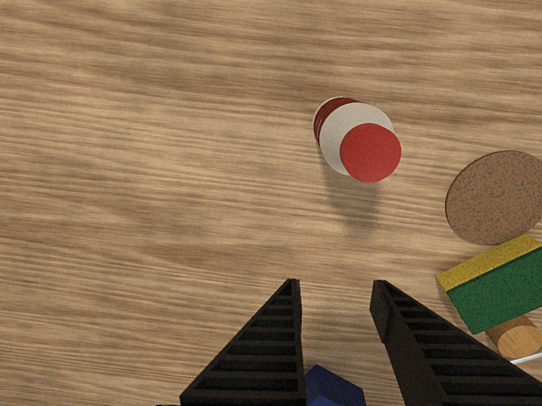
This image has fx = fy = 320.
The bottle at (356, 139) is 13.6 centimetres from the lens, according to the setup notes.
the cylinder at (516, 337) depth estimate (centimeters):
27.3
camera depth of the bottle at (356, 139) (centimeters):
13.6
